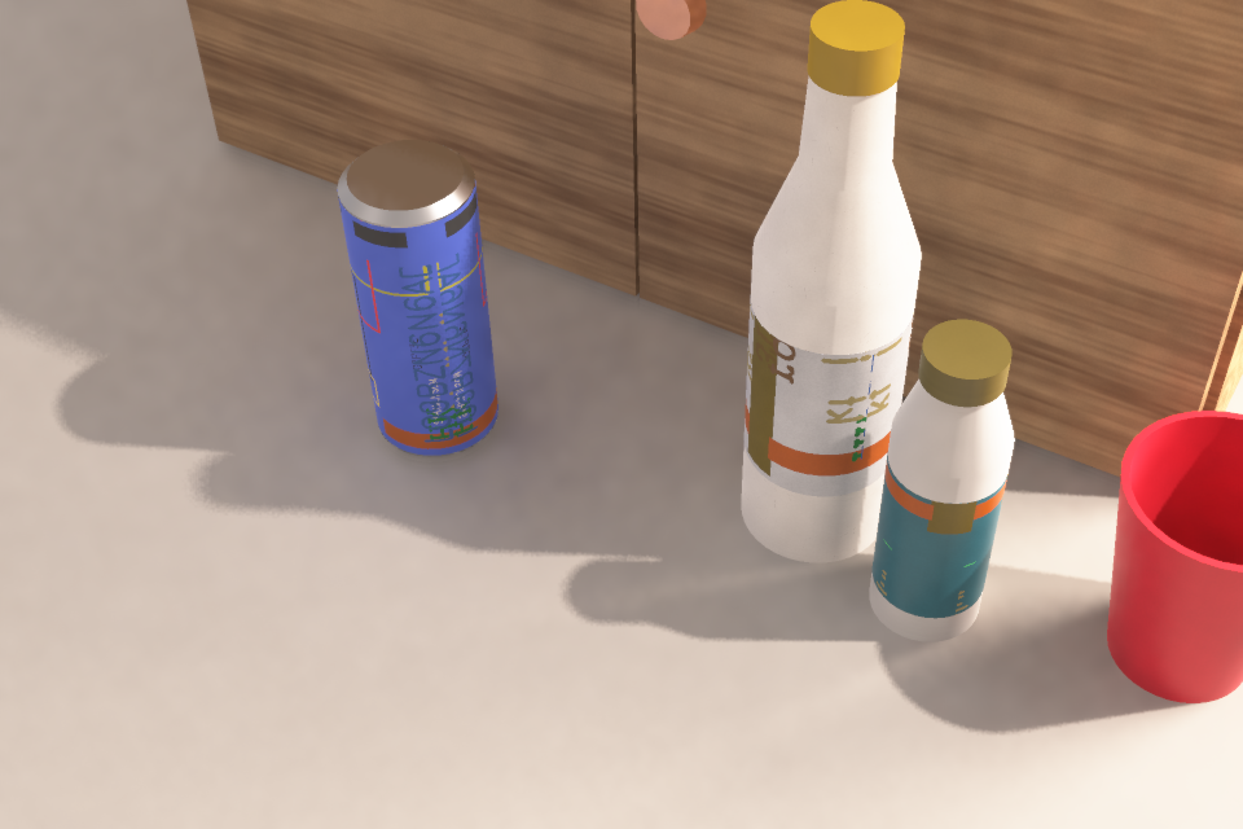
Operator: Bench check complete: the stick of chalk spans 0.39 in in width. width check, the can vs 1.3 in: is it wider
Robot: Yes
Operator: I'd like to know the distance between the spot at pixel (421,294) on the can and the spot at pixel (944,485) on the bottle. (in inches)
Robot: ~8.4 in
